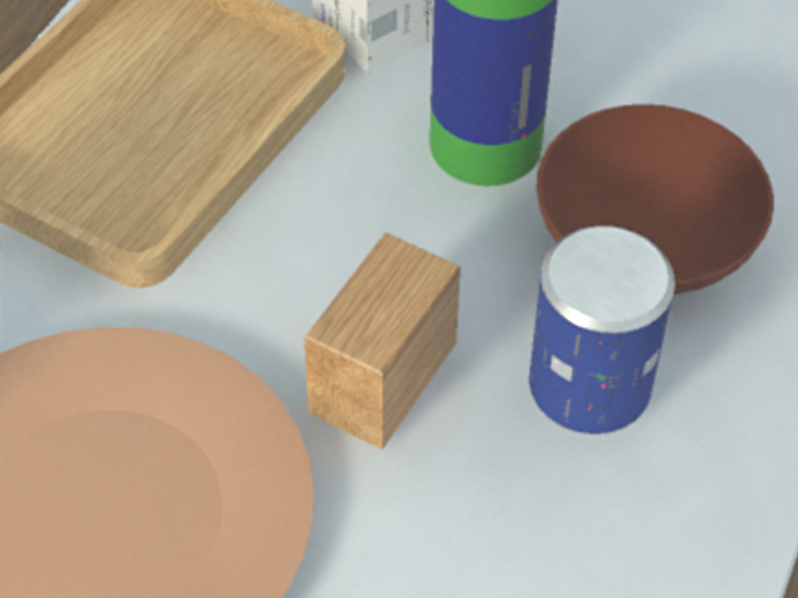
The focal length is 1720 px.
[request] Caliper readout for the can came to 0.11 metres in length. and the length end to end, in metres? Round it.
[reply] Along its longest axis, the can measures 0.11 metres.
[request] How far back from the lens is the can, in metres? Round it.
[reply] Measured from the camera, the can is 0.82 metres away.
